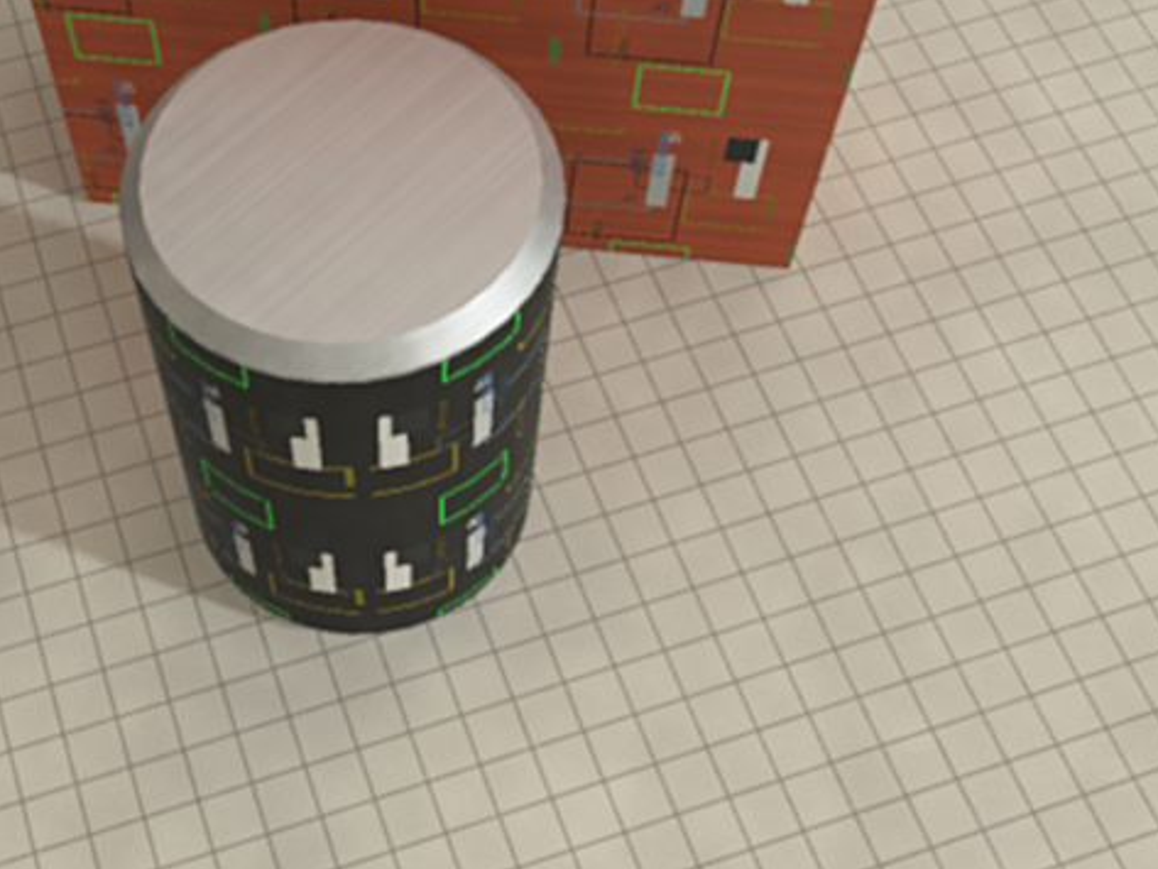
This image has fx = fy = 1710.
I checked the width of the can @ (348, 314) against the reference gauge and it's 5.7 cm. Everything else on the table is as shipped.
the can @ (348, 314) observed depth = 21.8 cm.
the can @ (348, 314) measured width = 5.7 cm.
